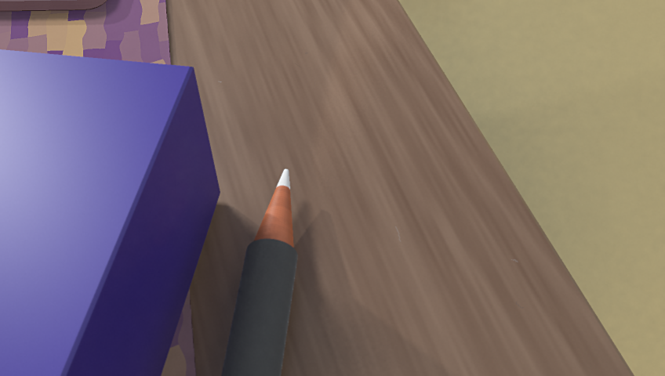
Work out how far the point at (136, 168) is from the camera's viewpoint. 18.7 cm
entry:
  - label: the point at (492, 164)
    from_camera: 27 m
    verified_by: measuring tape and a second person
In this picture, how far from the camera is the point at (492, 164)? I think there's been a mix-up: it looks like 26.7 cm, not 27 m.
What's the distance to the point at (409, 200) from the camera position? 25.7 cm
